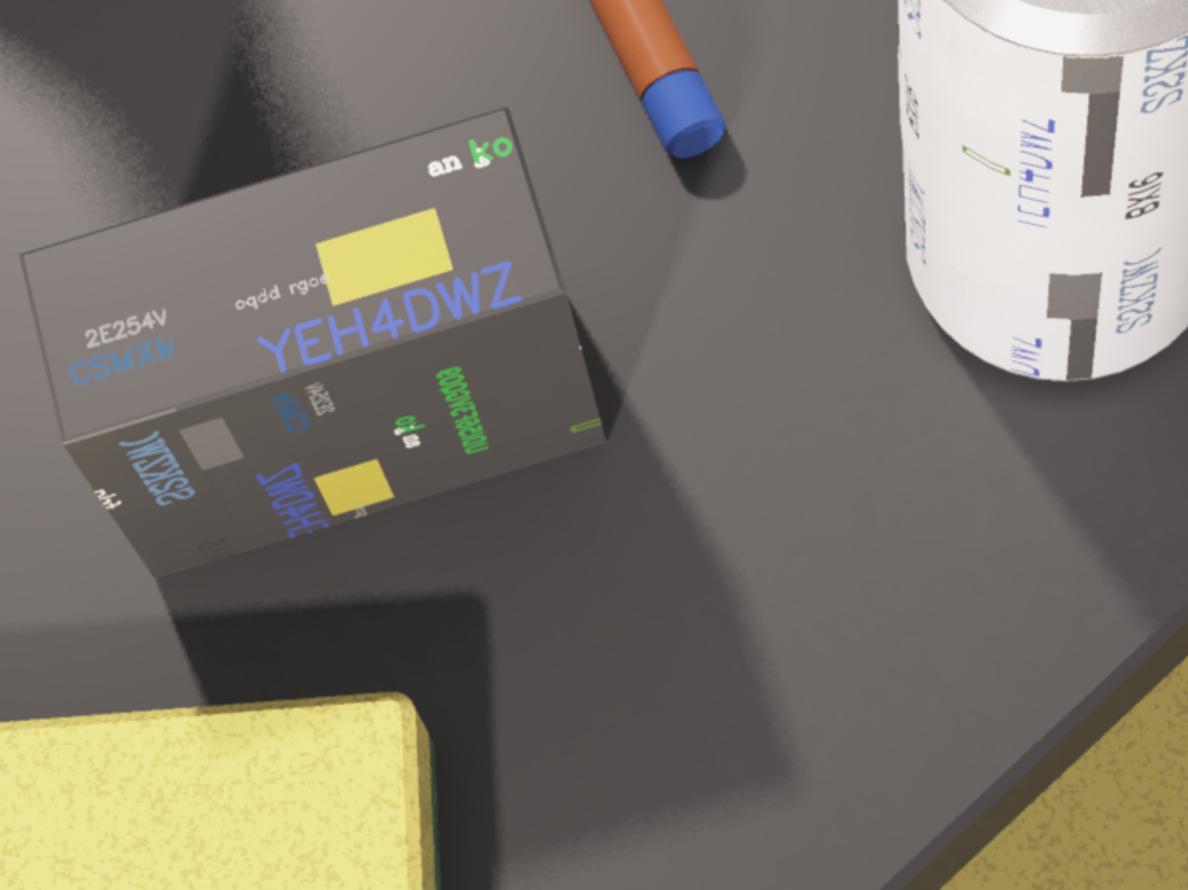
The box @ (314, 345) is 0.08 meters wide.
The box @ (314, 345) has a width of 0.08 meters.
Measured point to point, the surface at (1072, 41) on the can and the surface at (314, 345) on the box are 0.13 meters apart.
